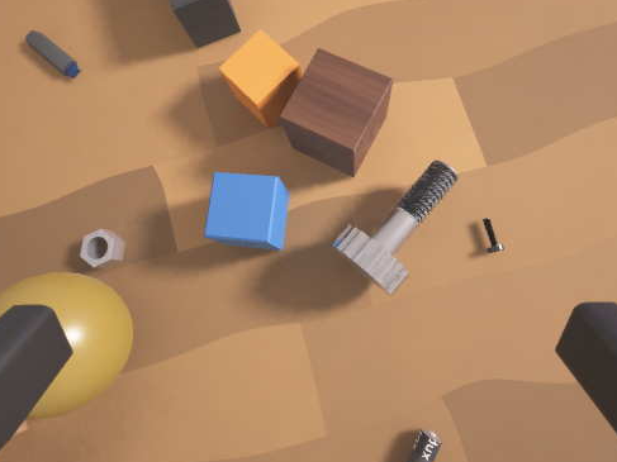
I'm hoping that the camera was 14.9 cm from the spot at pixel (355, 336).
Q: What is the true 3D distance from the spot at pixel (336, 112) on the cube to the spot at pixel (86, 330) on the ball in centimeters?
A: Around 14.8 cm.
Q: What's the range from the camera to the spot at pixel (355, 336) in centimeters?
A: It's 19.4 cm away.
